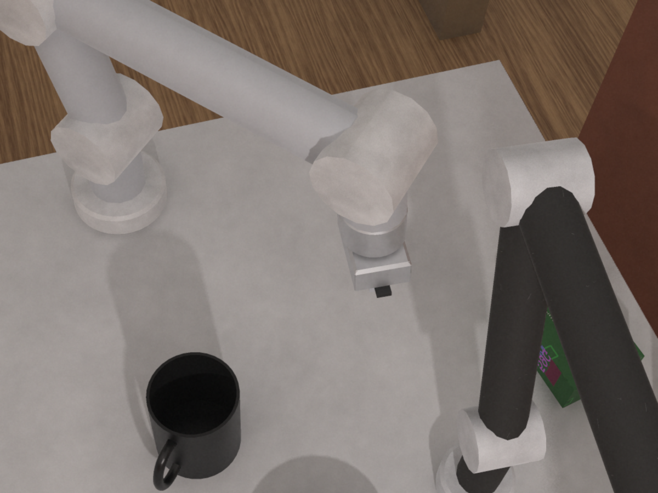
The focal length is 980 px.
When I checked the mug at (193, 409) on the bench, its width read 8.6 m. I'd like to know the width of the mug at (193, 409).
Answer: 8.6 m can't be right. It looks like about 8.6 centimeters.
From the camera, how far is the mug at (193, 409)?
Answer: 104.9 centimeters.
